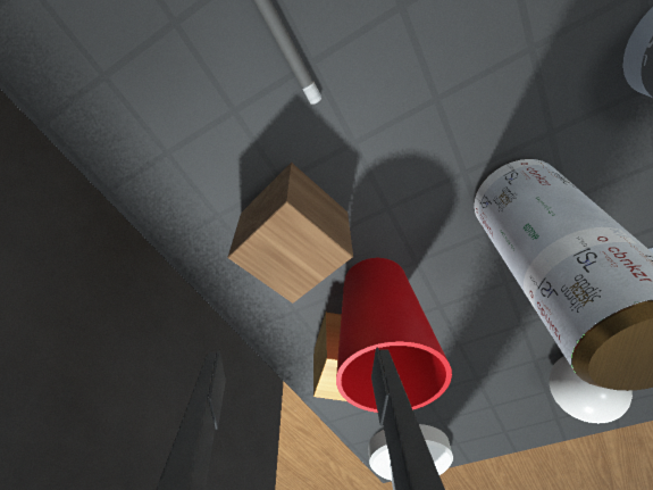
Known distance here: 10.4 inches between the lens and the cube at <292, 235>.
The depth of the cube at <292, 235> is 10.4 inches.
